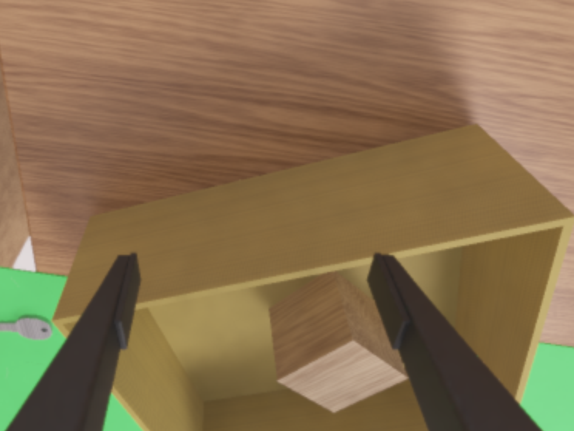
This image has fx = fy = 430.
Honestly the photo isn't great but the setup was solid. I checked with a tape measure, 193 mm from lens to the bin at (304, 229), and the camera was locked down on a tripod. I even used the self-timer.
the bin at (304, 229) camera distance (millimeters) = 193
